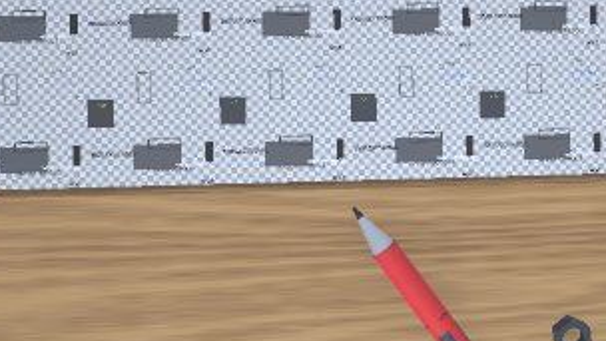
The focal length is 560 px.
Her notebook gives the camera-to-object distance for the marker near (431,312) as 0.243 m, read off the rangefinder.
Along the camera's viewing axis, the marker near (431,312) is 0.243 m out.
